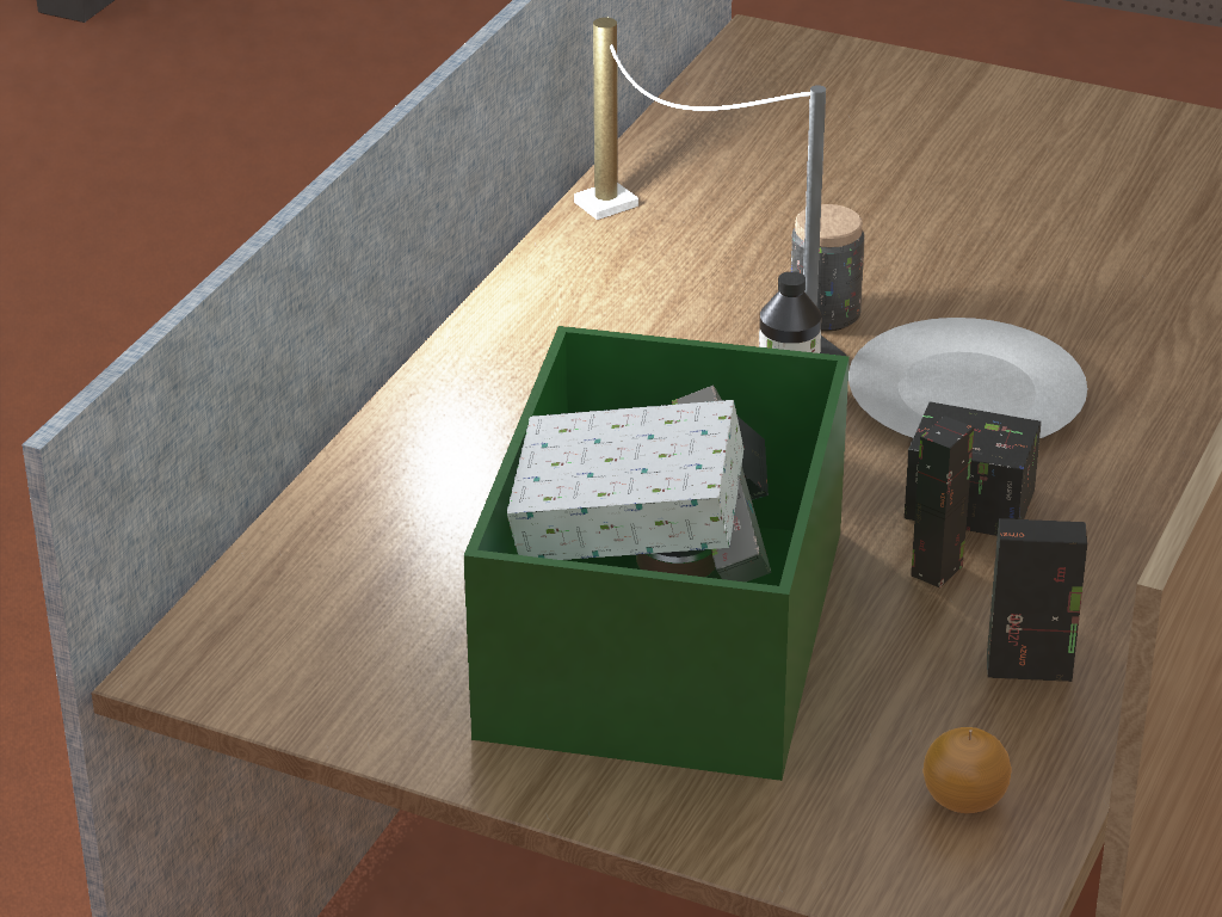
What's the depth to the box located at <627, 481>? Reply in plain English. Somewhere near 2.69 metres.
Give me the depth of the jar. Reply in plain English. 3.28 metres, roughly.
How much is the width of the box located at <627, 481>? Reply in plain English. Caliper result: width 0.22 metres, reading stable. 0.22 metres
